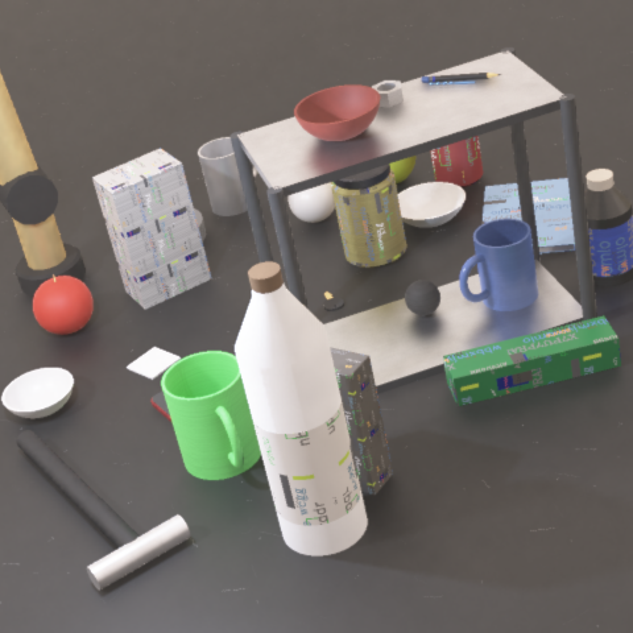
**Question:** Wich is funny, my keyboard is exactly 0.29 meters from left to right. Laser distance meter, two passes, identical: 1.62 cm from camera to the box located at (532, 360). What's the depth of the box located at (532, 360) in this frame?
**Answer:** Roughly 1.62 meters. The 1.62 cm figure must have the wrong number or unit.

